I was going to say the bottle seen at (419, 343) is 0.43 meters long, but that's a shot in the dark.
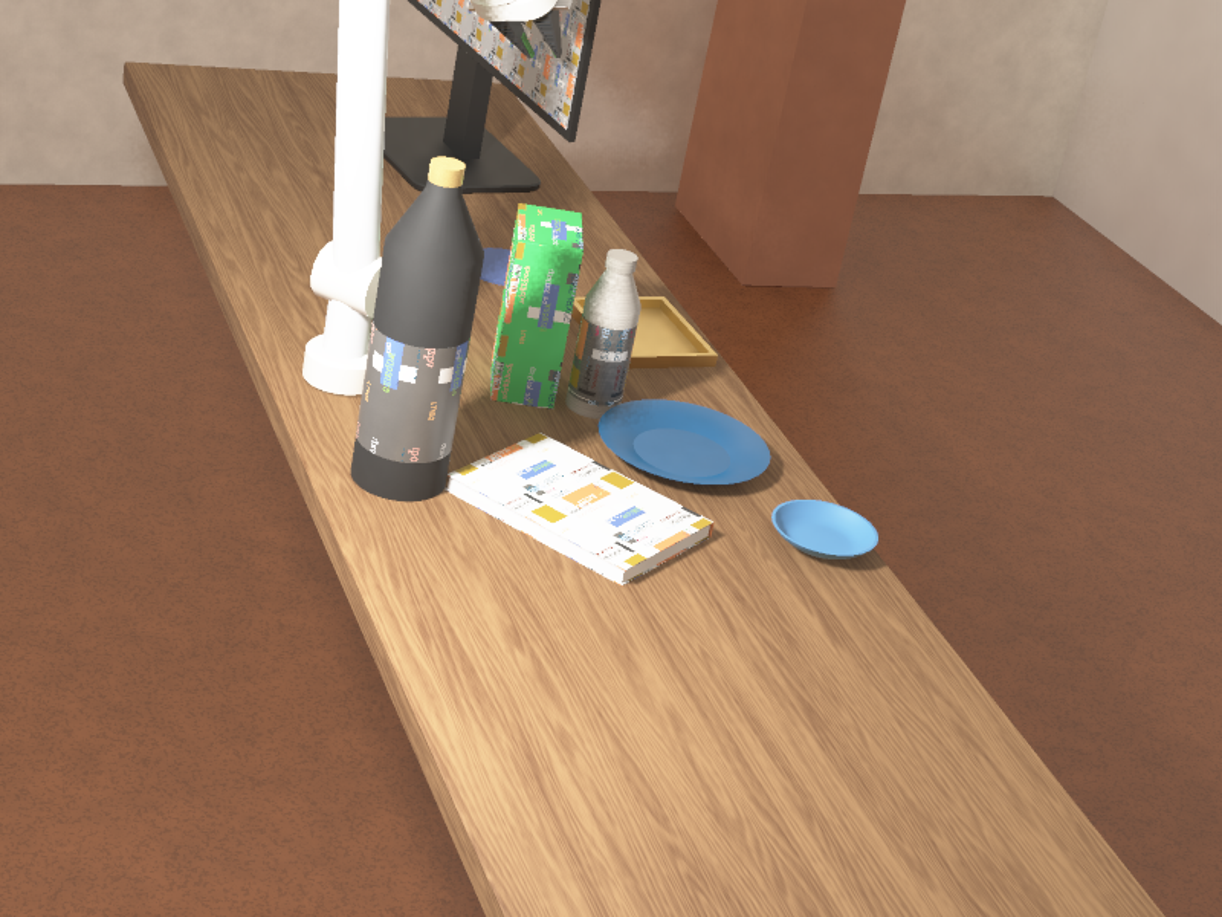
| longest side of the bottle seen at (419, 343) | 0.32 meters. |
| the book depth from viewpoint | 2.16 meters. |
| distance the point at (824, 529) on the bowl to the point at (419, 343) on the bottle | 0.44 meters. |
